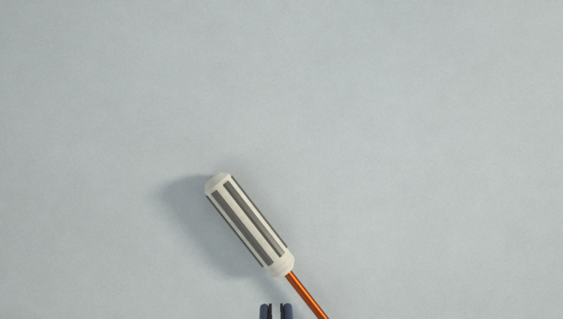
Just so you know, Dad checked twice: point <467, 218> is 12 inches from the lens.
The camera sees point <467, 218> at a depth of 12 inches.
